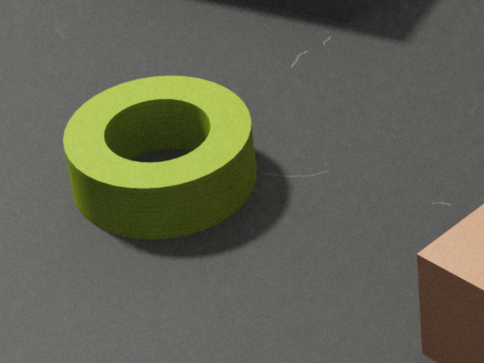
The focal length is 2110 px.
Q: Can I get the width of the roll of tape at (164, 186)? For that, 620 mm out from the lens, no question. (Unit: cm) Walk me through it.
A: Depth: about 62.0 cm, as given
Edge pixels: (69, 172), (253, 142)
Apparent size = sqrt((253 - 69)^2 + (172 - 142)^2) = 186 px
Real size = depth * apparent size / focal length = 62.0 * 186 / 2110 = 5.5 cm
